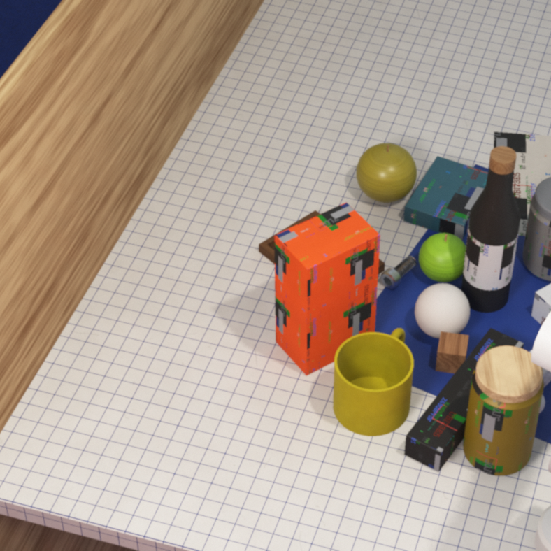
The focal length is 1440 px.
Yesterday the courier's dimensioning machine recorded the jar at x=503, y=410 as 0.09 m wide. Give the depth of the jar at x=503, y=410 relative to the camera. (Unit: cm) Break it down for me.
Real span ≈ 9.0 cm (given)
Endpoints: (468, 405), (537, 415)
Span in the image = √((537 - 468)² + (415 - 405)²) = 70 px
Distance from the camera = focal length × real span / span in the image = 1440 × 9.0 / 70 = 185.1 cm
